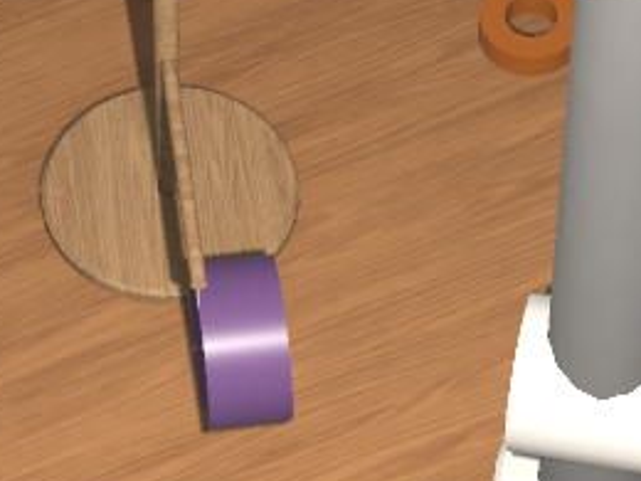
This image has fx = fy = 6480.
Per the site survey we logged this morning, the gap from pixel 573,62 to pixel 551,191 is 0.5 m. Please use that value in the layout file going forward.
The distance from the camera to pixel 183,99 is 4.28 m.
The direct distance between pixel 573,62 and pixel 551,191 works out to 0.5 m.
